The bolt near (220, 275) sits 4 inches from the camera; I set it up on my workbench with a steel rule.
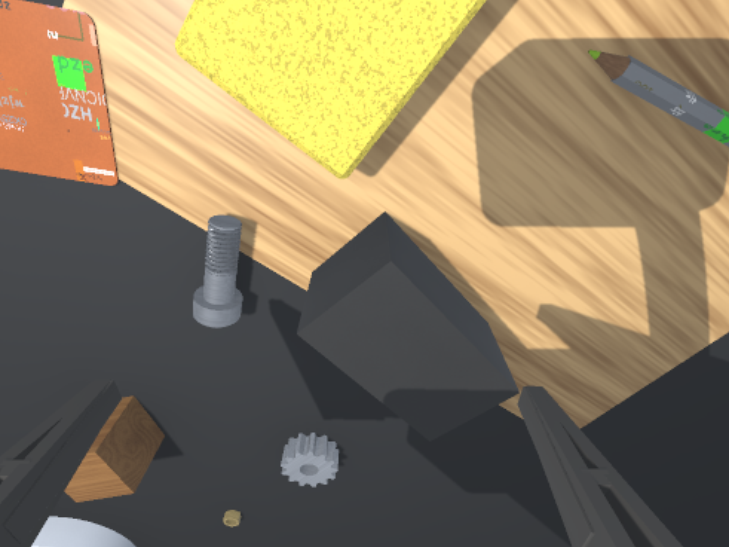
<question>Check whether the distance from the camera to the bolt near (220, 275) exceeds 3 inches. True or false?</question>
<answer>true</answer>
